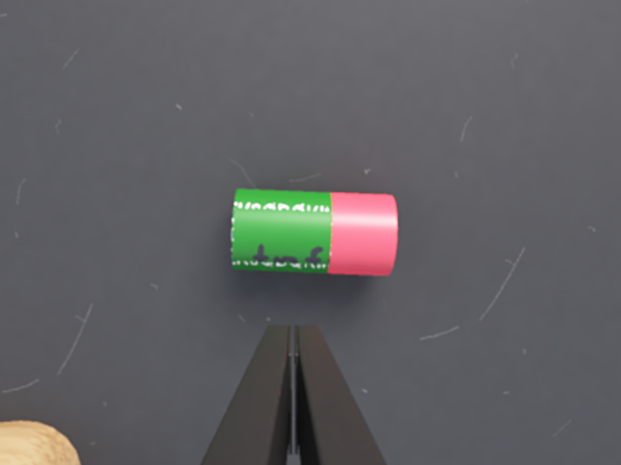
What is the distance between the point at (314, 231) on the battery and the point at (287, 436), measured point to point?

Roughly 6.6 cm

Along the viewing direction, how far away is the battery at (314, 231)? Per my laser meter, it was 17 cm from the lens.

17 cm

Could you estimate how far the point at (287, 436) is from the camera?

Roughly 12.2 cm

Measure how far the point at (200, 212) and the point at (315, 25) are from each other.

Roughly 7.2 cm

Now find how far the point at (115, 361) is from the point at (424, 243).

Roughly 11.6 cm

